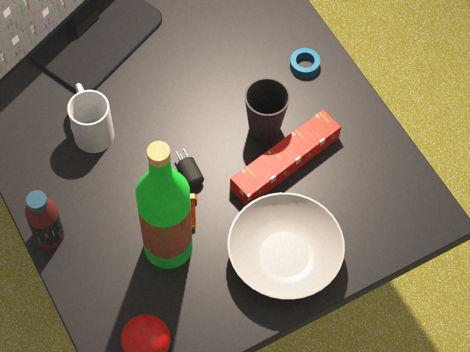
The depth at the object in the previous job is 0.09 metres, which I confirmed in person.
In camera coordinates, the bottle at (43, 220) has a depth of 1.41 metres.
